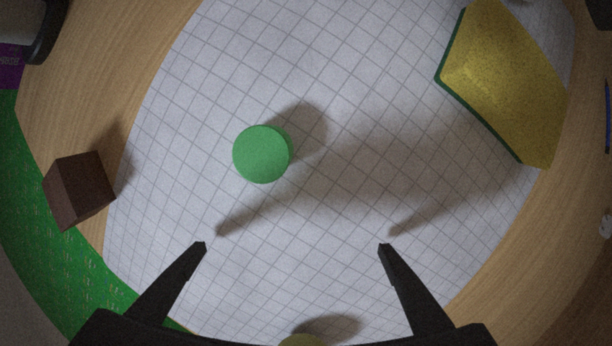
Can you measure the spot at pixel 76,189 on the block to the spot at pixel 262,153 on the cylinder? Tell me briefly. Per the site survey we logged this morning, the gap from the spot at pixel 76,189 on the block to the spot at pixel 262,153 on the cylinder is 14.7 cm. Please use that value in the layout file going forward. Based on your figure, 14.7 cm.
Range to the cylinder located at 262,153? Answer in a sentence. The depth is 11 cm.
